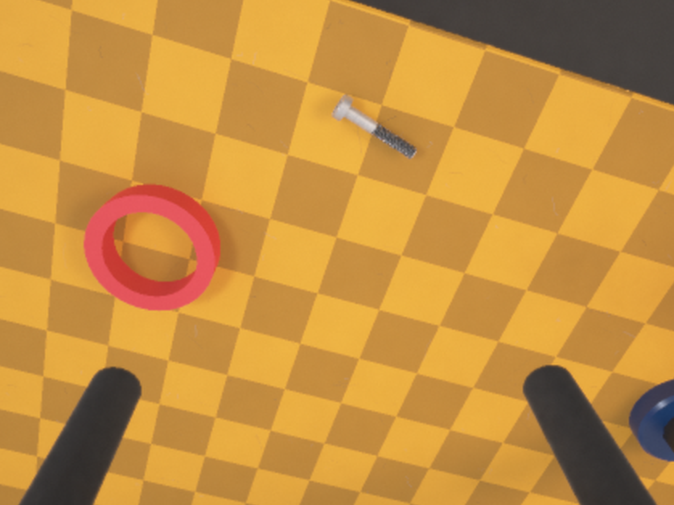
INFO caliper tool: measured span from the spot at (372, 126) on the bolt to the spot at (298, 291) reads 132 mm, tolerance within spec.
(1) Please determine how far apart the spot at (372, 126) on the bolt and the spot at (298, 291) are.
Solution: I get 132 mm.
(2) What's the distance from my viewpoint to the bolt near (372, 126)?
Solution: 306 mm.
